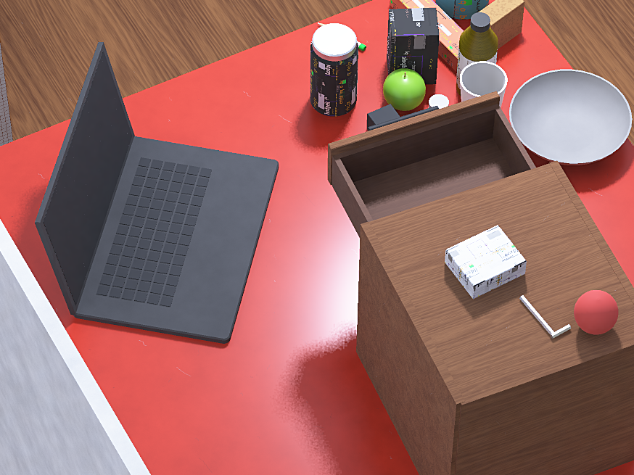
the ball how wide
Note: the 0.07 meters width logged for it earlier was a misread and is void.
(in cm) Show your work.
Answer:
Distance from the camera: about 342.4 cm
Edge pixels: (580, 296), (611, 328)
Span in pixels = sqrt((611 - 580)^2 + (328 - 296)^2) = 45 px
Focal length: about 2610 px
True span = distance from the camera * span in pixels / focal length = 342.4 * 45 / 2610 = 5.9 cm
